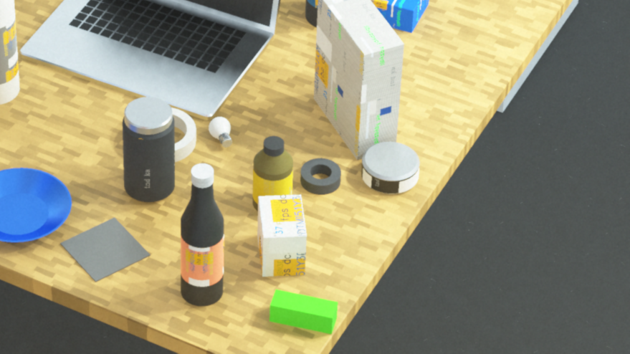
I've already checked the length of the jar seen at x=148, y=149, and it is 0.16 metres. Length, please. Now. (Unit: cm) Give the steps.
Physical size ~ 16.0 cm (your figure)
There's nothing to calculate: the length is 16.0 cm.
